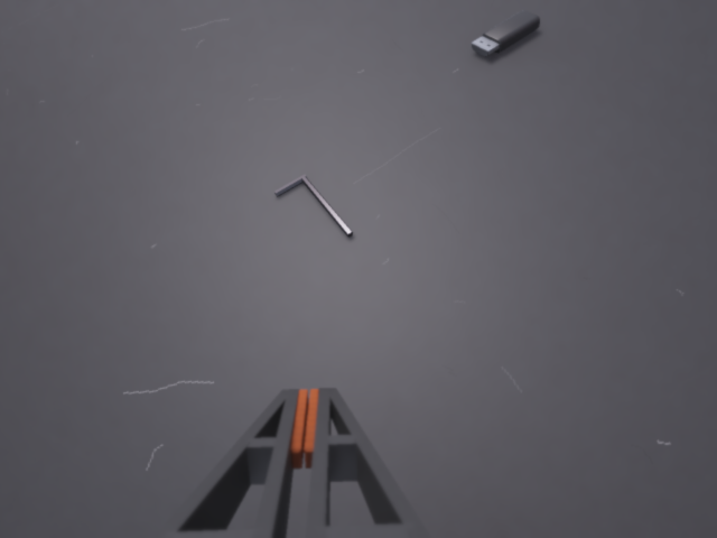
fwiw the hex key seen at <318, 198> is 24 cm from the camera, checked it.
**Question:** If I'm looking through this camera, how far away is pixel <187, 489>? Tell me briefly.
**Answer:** The distance between the lens and pixel <187, 489> is 17.1 cm.

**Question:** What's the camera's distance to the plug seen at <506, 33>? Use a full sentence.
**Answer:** Along the camera's viewing axis, the plug seen at <506, 33> is 28.2 cm out.

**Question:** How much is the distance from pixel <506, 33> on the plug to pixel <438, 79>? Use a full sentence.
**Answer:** Measured in 3D, the distance from pixel <506, 33> on the plug to pixel <438, 79> is 4.9 cm.

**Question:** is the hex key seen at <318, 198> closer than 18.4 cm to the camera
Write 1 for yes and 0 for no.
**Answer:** 0

